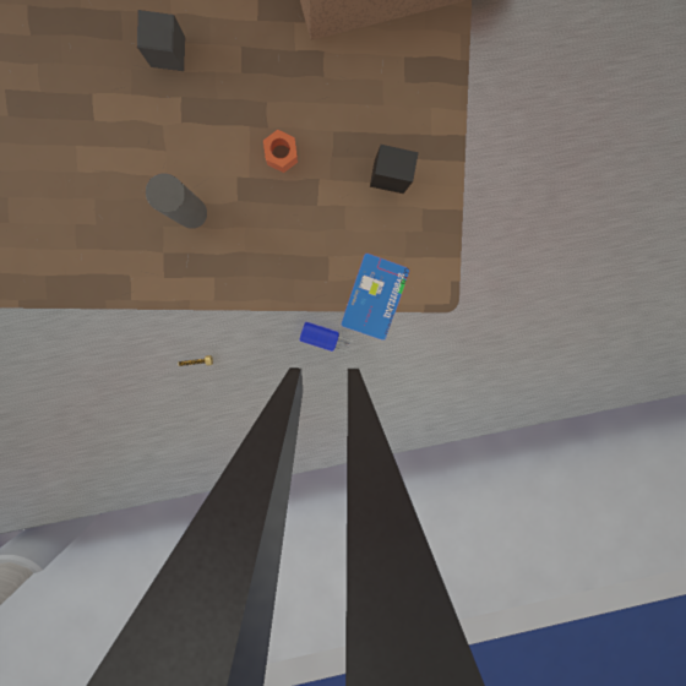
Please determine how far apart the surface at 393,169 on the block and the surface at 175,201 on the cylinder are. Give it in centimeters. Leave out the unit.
20.8
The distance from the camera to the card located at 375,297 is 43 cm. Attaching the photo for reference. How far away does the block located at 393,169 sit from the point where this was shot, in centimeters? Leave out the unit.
37.8
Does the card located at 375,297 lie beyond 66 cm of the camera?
No
